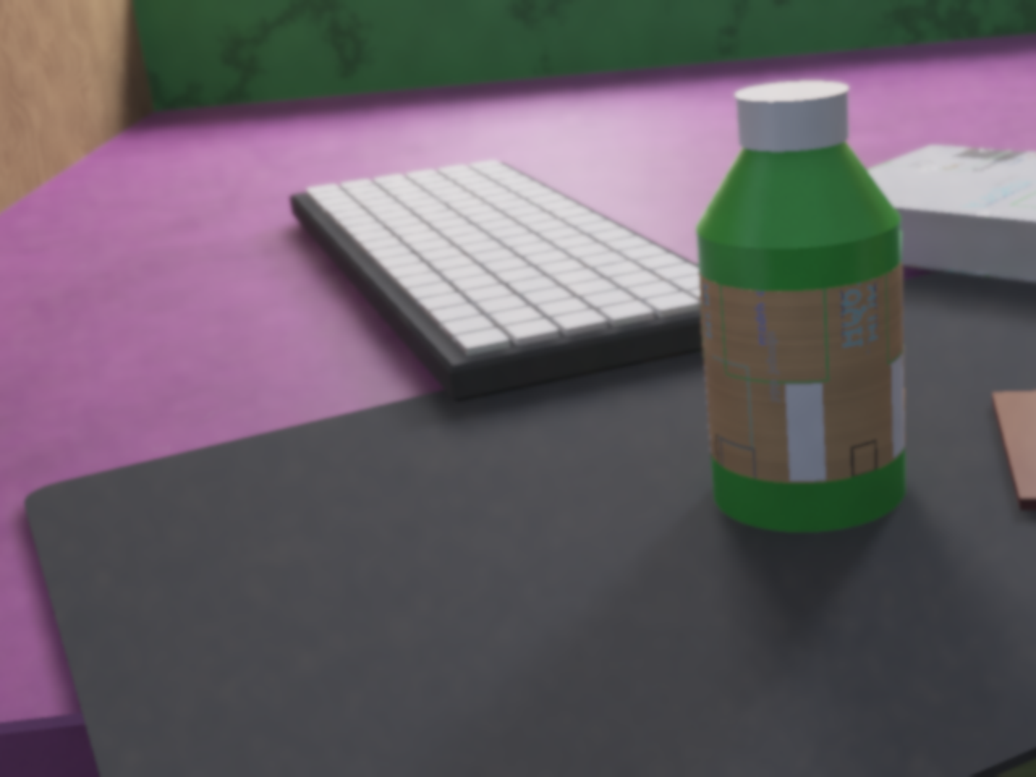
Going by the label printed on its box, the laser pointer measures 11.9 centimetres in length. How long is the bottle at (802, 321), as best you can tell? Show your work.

Depth ≈ 38.6 cm
Endpoints: (794, 83), (806, 531)
Apparent size = sqrt((806 - 794)^2 + (531 - 83)^2) = 448 px
Focal length ≈ 1430 px
True size = depth * apparent size / focal length = 38.6 * 448 / 1430 = 12.1 cm
